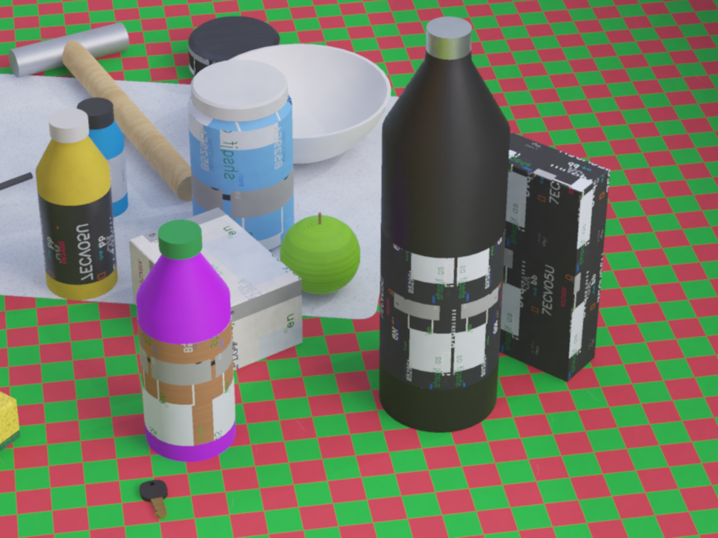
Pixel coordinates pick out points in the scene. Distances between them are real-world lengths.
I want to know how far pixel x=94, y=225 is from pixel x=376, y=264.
approximately 0.2m

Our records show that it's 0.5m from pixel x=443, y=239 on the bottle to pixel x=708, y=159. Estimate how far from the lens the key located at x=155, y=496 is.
approximately 1.6m

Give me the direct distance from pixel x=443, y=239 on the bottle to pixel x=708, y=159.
0.5m

